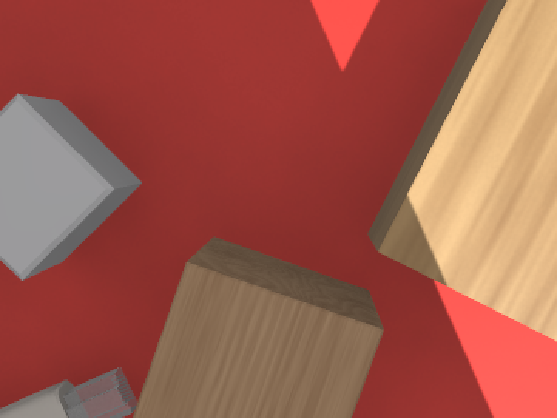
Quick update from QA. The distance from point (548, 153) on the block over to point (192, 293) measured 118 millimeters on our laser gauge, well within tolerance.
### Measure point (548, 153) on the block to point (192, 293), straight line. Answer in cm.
11.8 cm

